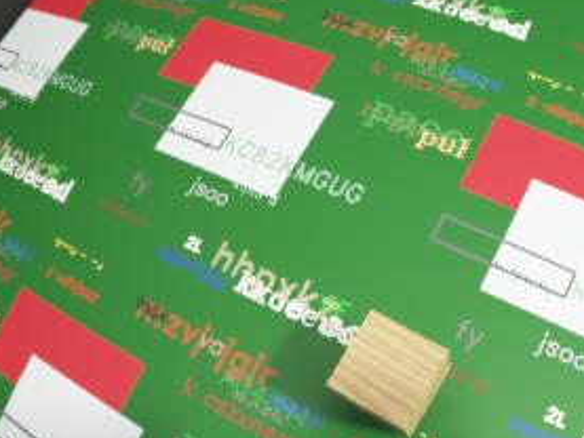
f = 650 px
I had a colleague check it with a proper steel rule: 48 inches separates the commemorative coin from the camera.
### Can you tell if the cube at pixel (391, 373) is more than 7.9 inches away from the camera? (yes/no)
Yes

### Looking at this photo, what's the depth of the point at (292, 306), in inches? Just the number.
11.9

